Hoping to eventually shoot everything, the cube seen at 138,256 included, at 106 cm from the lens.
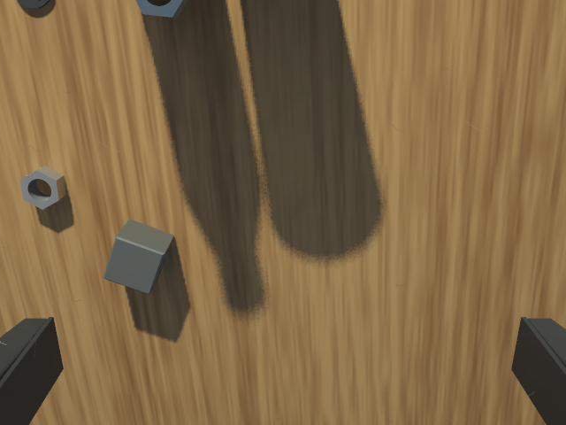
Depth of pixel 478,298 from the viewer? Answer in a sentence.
The scene depth at pixel 478,298 is 40.9 cm.

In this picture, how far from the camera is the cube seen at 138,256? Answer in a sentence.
The range from the camera to the cube seen at 138,256 is 35.8 cm.

